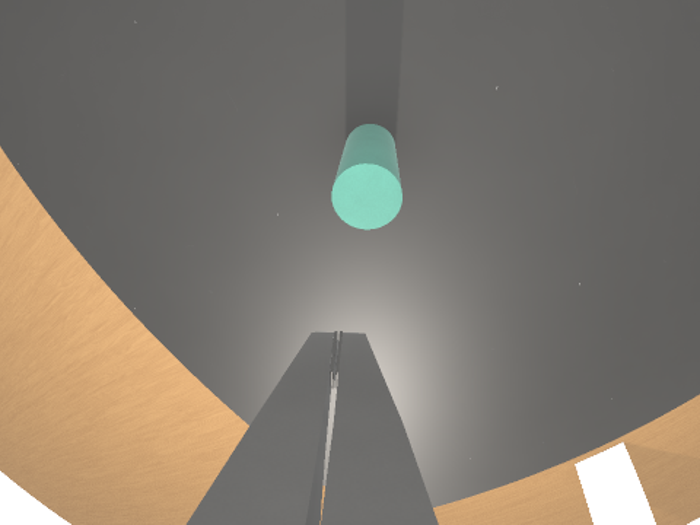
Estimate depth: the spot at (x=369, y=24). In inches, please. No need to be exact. 9 inches.
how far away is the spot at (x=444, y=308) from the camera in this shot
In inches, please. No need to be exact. 13 inches.
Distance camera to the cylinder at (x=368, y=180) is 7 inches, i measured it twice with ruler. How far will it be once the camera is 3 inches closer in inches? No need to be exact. 4 inches.
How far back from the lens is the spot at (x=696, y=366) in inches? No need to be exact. 13 inches.
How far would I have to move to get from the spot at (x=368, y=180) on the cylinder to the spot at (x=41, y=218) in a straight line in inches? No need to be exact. 64 inches.
